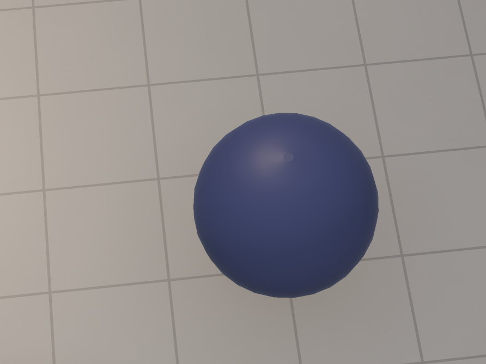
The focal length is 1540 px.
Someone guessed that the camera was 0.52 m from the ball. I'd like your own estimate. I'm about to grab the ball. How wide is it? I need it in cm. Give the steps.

Distance from the camera ≈ 46.3 cm
Opposite edges: (193, 205), (378, 205)
Size in pixels = 378 - 193 = 185 px
Actual size = distance from the camera · size in pixels / focal length = 46.3 · 185 / 1540 = 5.6 cm
